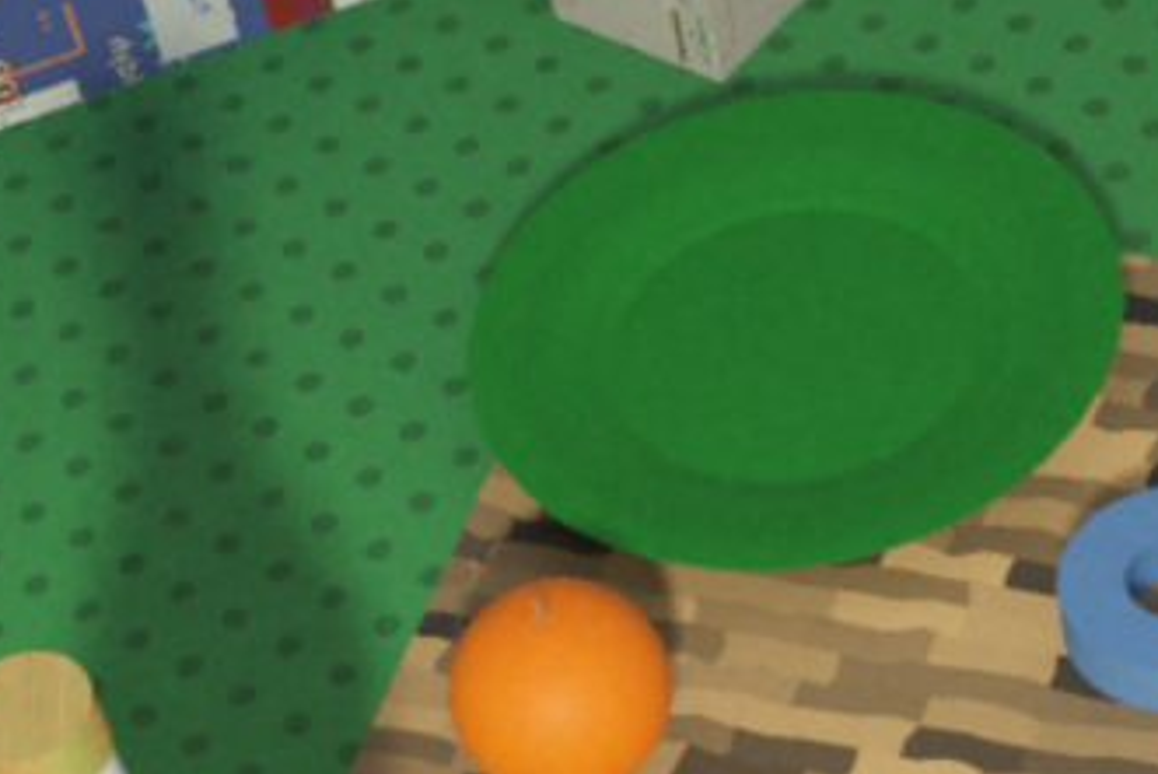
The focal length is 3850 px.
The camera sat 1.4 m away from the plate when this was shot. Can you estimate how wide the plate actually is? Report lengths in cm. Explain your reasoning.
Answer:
Depth ~ 140.0 cm (as stated)
Endpoints: (470, 330), (1121, 330)
Span in pixels = 1121 - 470 = 651 px
Real span = depth * span in pixels / focal length = 140.0 * 651 / 3850 = 23.7 cm
